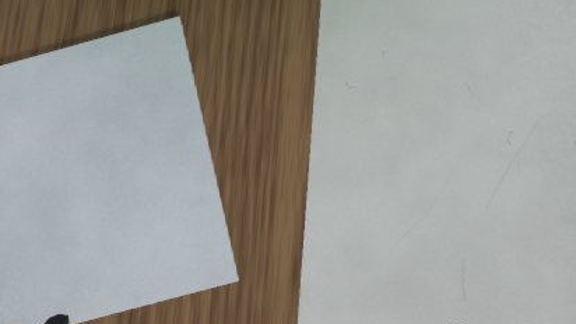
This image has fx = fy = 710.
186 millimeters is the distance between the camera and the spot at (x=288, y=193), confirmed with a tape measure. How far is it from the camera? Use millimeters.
186 millimeters
